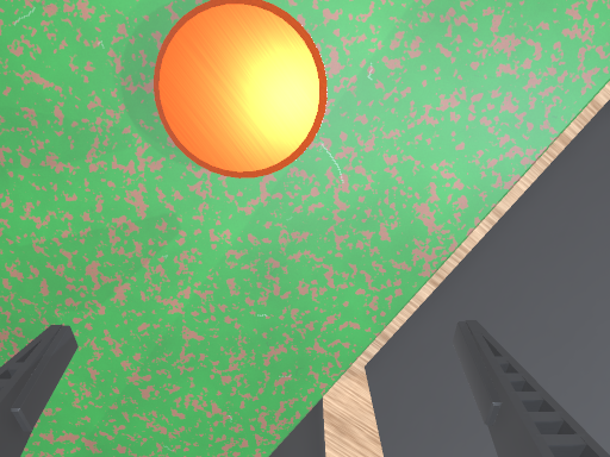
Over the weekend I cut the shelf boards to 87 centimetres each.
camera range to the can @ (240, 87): 21 centimetres
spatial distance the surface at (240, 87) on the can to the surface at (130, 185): 10 centimetres
